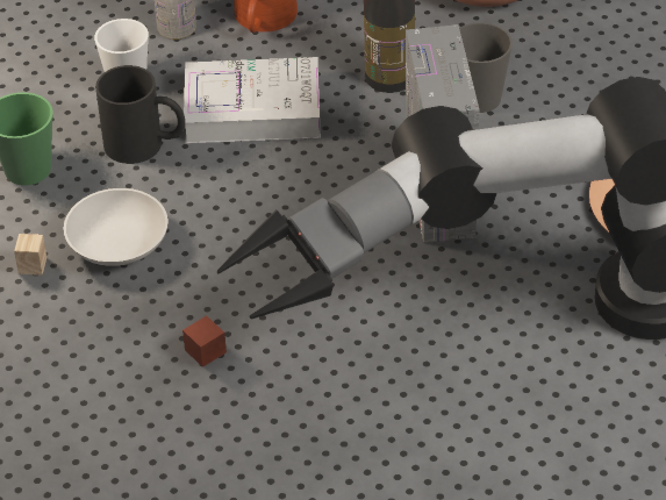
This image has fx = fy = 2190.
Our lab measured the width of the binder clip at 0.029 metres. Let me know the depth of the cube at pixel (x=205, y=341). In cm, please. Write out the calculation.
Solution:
Physical span ~ 4.8 cm
Edges: (187, 351), (222, 330)
Apparent span = sqrt((222 - 187)**2 + (351 - 330)**2) = 41 px
Depth = focal length * physical span / apparent span = 2190 * 4.8 / 41 = 256.4 cm
